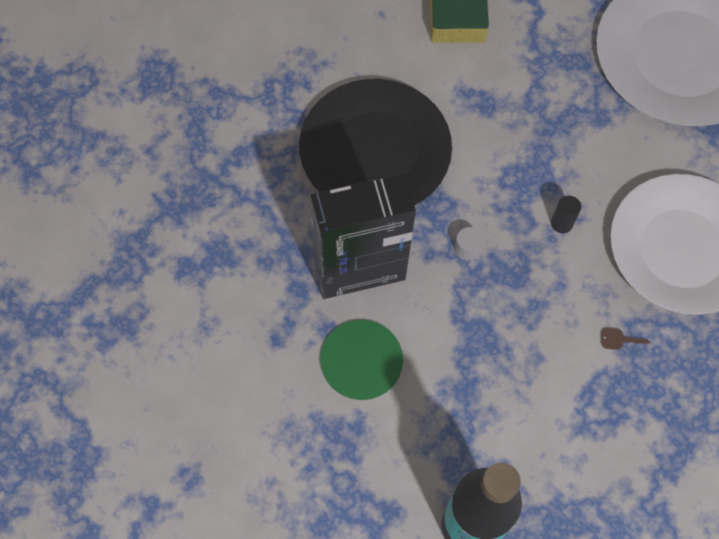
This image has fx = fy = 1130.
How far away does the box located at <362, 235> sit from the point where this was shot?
Close to 42.7 inches.

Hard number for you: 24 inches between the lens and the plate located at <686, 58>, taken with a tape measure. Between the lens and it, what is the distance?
Using the given value, 24 inches.

